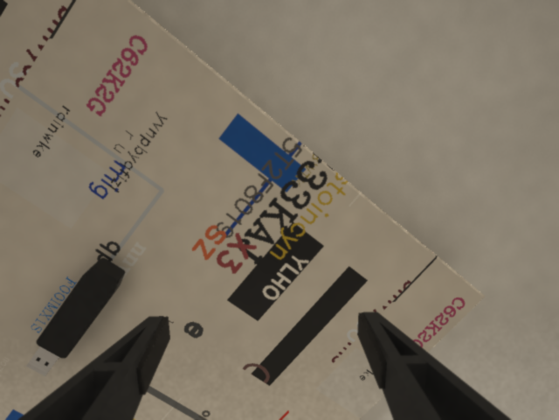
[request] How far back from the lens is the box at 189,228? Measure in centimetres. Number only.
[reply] 14.1
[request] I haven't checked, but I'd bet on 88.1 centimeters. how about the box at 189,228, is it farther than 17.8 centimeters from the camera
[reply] No.
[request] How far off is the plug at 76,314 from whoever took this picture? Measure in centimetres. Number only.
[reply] 13.7
